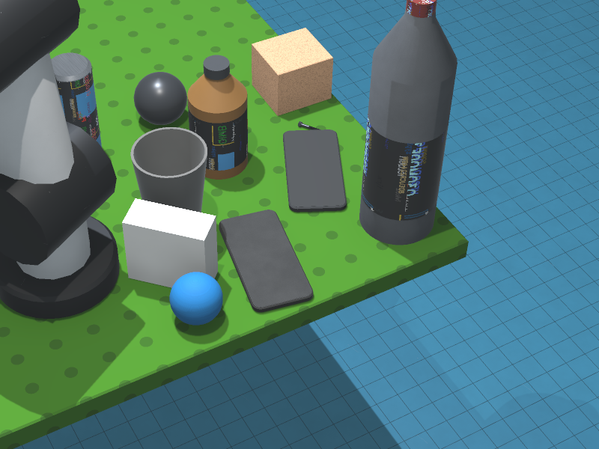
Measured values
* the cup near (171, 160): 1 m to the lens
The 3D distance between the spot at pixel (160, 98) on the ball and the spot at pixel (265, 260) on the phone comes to 0.2 m.
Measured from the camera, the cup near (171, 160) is 1 m away.
